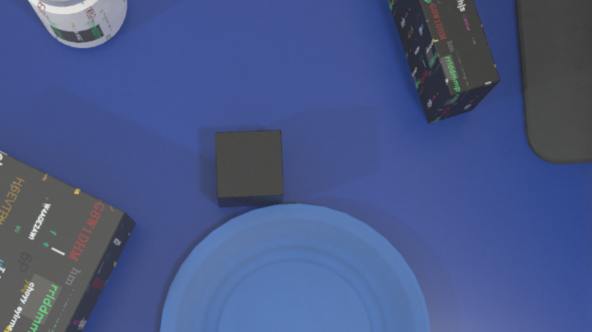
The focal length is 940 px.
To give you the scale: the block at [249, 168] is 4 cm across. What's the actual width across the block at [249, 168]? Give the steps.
Real size = 4.0 cm, as given
No estimate is needed, so the answer is 4.0 cm.
